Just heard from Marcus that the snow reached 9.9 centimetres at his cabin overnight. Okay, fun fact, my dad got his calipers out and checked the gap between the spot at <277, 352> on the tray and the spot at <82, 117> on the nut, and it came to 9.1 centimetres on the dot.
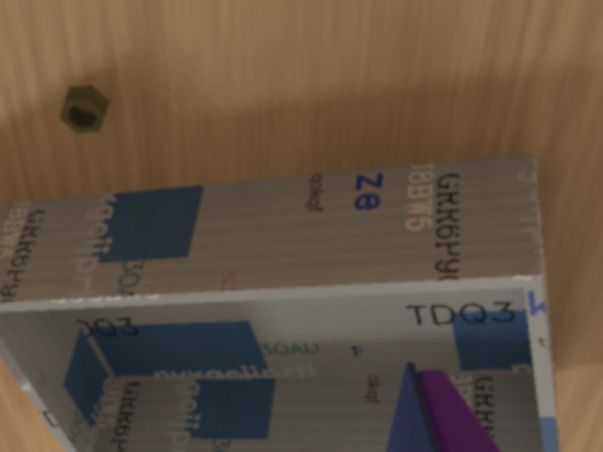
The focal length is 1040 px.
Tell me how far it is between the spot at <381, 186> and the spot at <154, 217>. ~5.1 centimetres.
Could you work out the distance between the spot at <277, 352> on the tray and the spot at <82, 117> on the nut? 9.1 centimetres.
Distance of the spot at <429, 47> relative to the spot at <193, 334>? ~11.1 centimetres.
